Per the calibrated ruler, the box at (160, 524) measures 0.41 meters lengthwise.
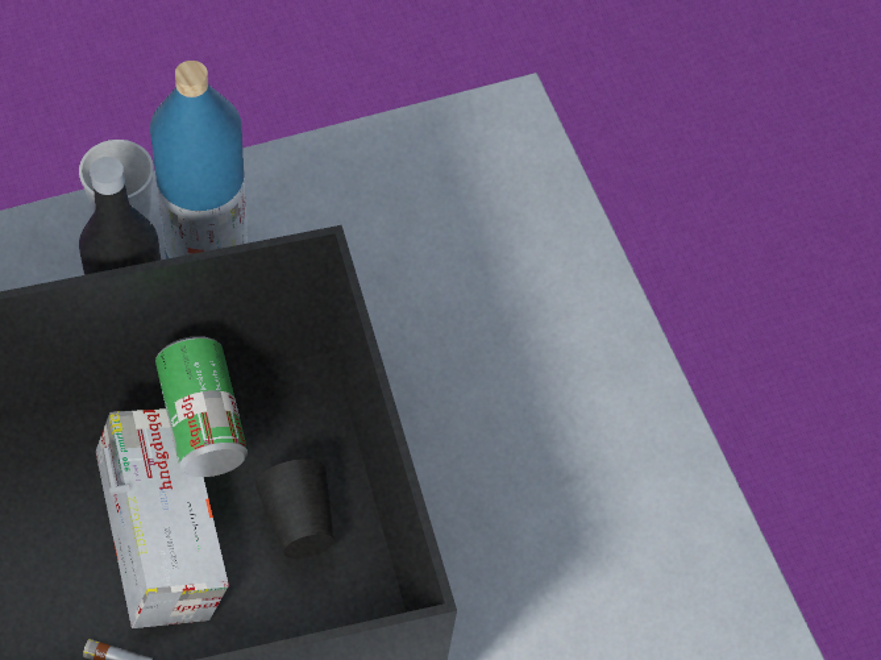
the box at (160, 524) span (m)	0.41
